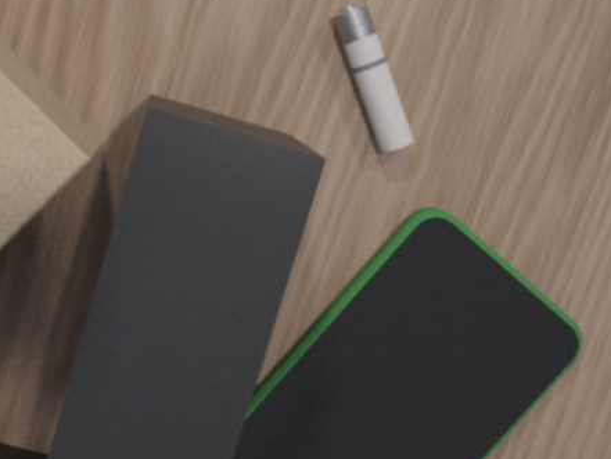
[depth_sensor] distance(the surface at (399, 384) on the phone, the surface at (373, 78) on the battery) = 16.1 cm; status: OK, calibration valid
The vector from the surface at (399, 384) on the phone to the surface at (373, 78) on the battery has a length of 16.1 cm.
